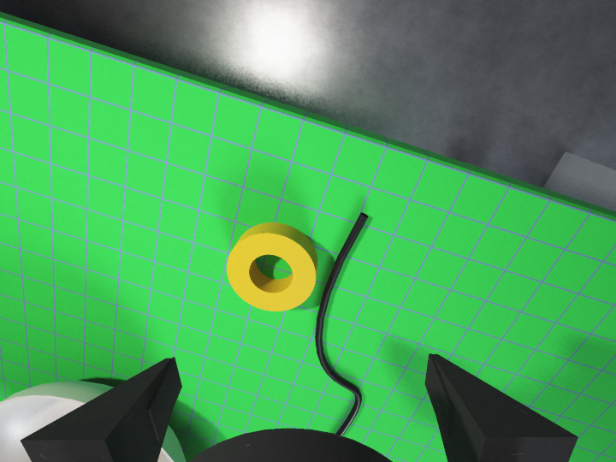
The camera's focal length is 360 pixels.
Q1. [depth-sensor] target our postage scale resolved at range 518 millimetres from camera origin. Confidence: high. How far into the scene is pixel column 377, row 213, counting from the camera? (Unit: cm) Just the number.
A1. 24.8

